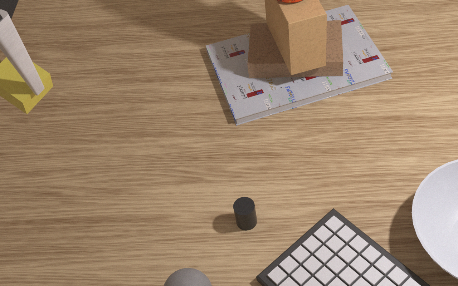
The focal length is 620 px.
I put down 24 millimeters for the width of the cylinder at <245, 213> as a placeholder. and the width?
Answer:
25 millimeters
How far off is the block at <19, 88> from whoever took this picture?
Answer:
684 millimeters
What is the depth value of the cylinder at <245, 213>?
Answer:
743 millimeters
